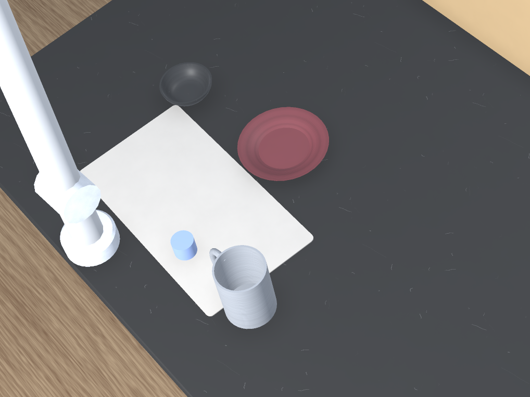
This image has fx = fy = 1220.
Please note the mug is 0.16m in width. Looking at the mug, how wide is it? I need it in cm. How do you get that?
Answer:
Real size = 16.0 cm (from the question)
So the width is 16.0 cm.
